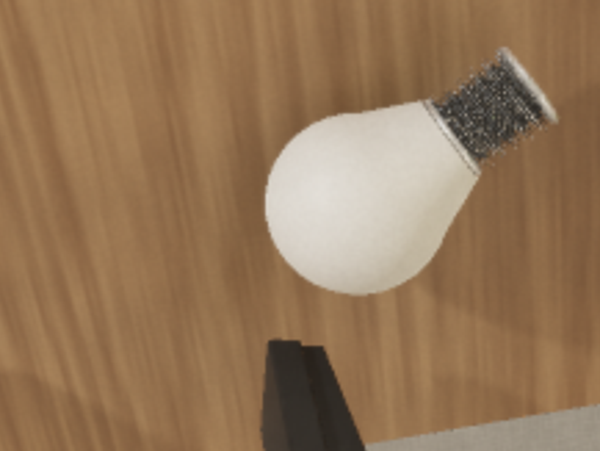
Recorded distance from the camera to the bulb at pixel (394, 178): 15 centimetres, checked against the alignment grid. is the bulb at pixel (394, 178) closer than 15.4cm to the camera Yes.
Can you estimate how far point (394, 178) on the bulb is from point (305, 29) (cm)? 2.7cm.
